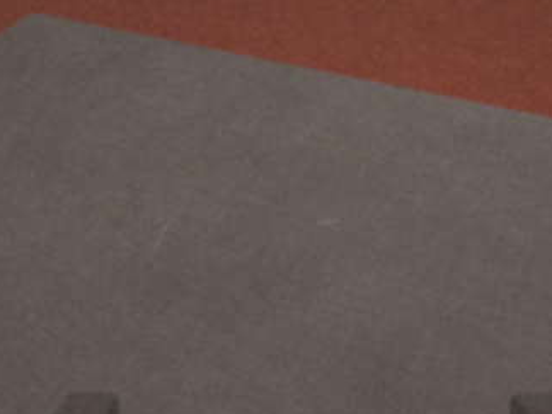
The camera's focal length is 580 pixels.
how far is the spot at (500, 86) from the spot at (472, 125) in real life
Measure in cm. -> 175.2
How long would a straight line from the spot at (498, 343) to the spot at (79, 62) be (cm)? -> 45.8
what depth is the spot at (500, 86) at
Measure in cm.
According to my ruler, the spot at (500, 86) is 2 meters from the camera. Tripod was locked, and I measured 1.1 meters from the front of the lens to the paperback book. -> 200
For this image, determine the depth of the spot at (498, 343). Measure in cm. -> 29.9
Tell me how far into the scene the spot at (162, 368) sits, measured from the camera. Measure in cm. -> 31.1
